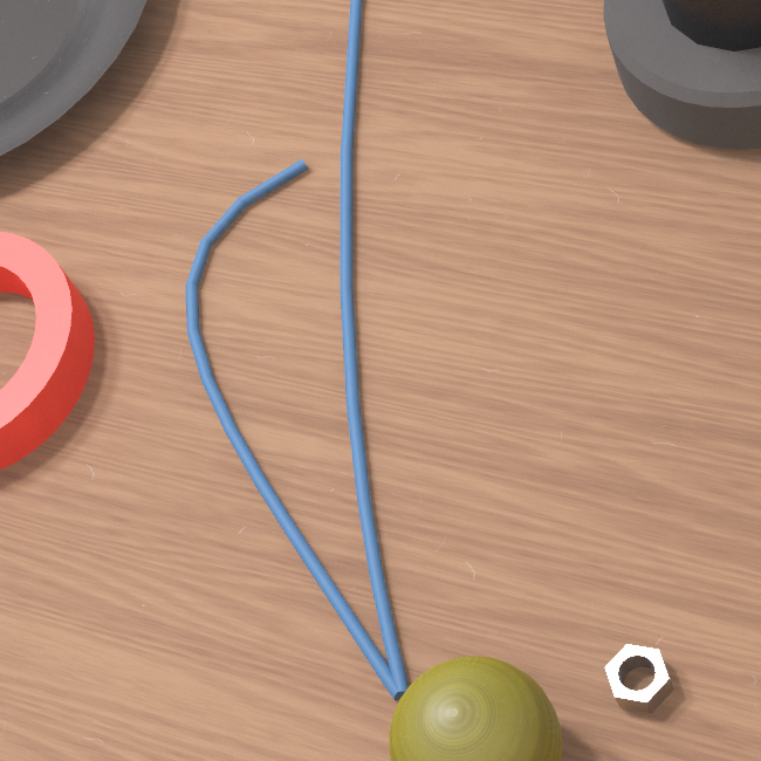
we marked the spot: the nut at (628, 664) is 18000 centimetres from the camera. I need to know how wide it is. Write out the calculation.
18000 centimetres can't be right, so I'll go by the picture.
Depth ≈ 67.5 cm
Endpoints: (611, 688), (666, 668)
Apparent size = √((666 - 611)² + (688 - 668)²) = 59 px
Focal length ≈ 2020 px
True size = depth × apparent size / focal length = 67.5 × 59 / 2020 = 2.0 cm
